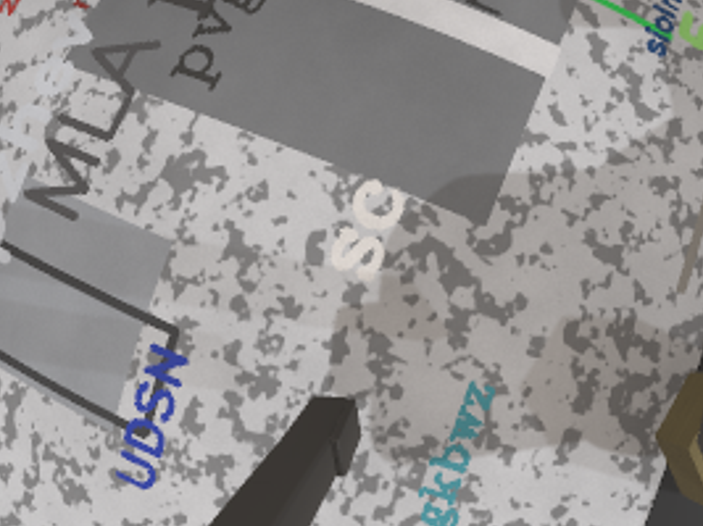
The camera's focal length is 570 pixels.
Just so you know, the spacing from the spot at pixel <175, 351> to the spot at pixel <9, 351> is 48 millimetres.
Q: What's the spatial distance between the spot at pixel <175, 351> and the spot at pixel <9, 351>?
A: 48 millimetres
